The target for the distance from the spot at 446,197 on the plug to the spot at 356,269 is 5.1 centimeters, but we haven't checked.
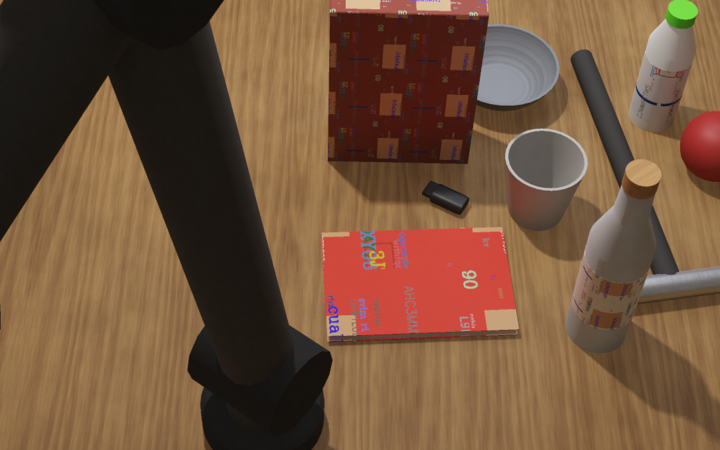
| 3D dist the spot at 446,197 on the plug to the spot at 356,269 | 13.1 centimeters |
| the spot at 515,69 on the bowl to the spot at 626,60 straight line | 13.3 centimeters |
